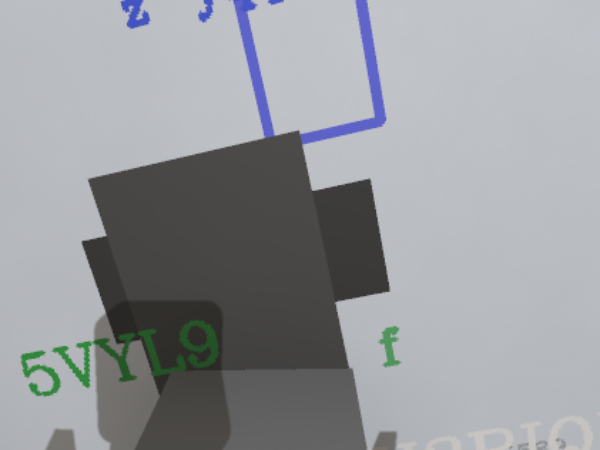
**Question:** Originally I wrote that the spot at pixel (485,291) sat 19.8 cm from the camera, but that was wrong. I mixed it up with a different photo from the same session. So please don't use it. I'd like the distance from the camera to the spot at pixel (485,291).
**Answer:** The camera sees the spot at pixel (485,291) at a depth of 15.9 cm.

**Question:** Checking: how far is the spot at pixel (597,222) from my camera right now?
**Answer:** Along the camera's viewing axis, the spot at pixel (597,222) is 15.4 cm out.

